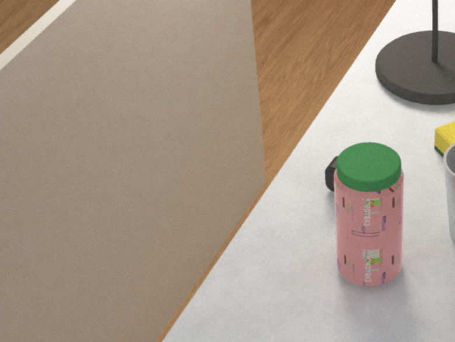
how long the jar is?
Approx. 16.3 cm
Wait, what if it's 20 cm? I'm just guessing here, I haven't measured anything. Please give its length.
Approx. 16.3 cm
